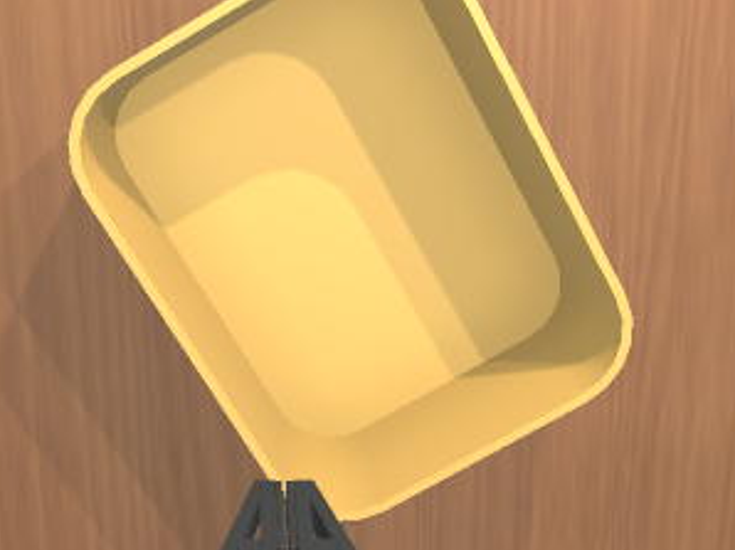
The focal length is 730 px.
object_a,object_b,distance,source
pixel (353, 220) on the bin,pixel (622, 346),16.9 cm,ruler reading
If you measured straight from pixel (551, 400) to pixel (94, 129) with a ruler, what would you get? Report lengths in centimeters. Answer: Going straight from pixel (551, 400) to pixel (94, 129) covers 29.1 cm.
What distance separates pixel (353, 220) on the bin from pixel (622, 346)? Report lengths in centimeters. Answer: In the real scene, pixel (353, 220) on the bin and pixel (622, 346) are separated by 16.9 cm, point to point.
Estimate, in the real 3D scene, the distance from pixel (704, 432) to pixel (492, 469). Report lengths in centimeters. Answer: From pixel (704, 432) to pixel (492, 469) it is 14.8 cm.
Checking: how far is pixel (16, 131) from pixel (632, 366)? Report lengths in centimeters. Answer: The straight-line distance between pixel (16, 131) and pixel (632, 366) is 42.8 cm.
